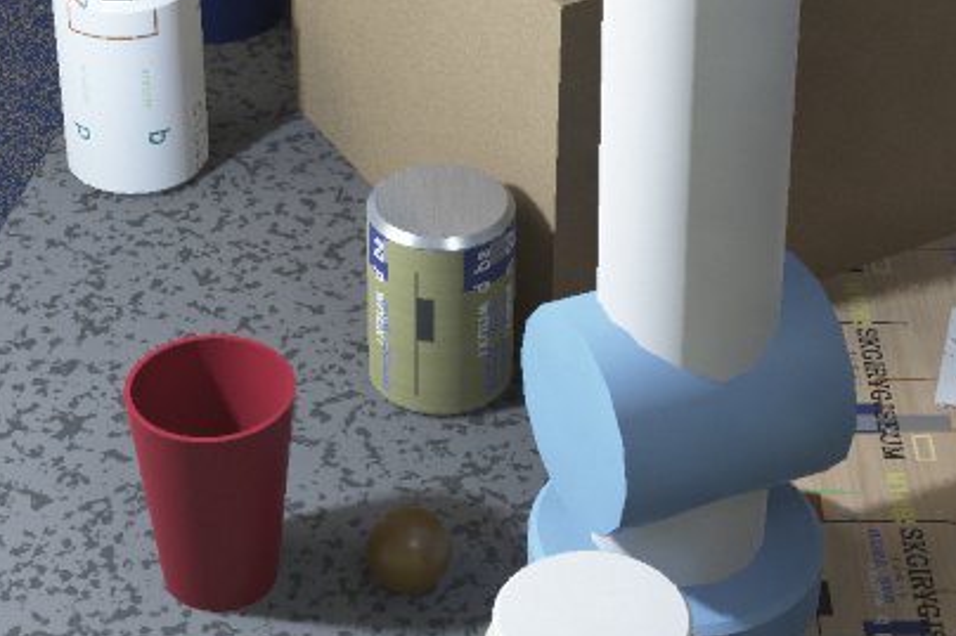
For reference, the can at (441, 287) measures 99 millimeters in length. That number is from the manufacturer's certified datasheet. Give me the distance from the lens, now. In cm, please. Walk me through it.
True size ≈ 9.9 cm, as given
Endpoints: (441, 164), (441, 414)
Size in the image = 414 - 164 = 250 px
Focal length ≈ 2530 px
Depth = focal length * true size / size in the image = 2530 * 9.9 / 250 = 100.2 cm
